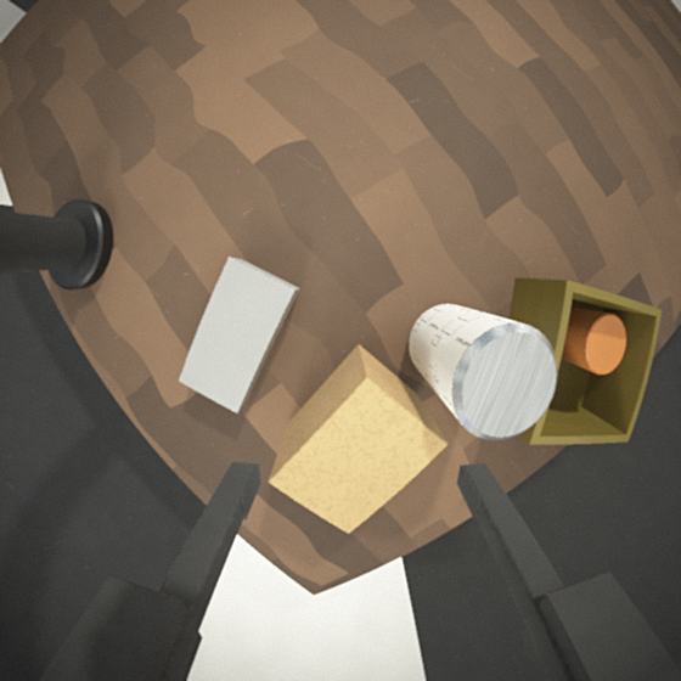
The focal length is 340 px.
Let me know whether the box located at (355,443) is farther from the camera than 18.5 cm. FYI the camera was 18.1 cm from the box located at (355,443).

no

